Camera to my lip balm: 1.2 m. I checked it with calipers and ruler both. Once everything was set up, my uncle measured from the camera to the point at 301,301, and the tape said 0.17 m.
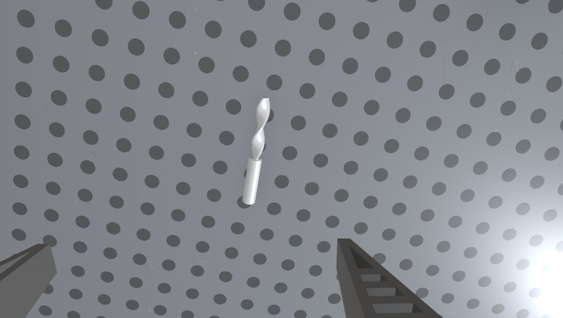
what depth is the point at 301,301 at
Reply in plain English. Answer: No need to estimate: it's 0.17 m.
